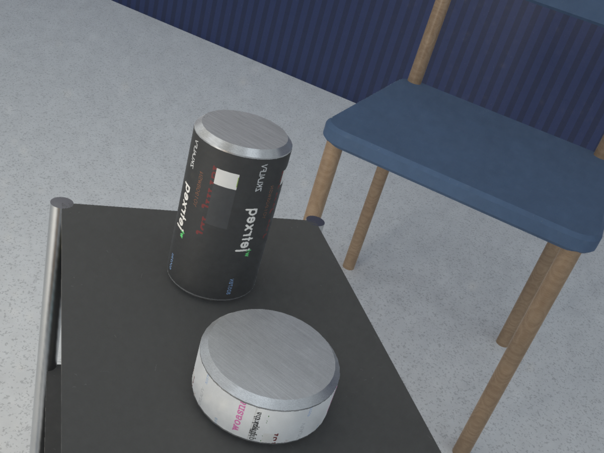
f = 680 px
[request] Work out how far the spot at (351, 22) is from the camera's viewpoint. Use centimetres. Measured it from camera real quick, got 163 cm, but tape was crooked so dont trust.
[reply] It's 249 cm away.
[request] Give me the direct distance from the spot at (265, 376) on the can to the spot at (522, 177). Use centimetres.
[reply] The distance is about 78.5 cm.
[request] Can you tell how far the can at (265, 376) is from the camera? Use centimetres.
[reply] About 38.1 cm.
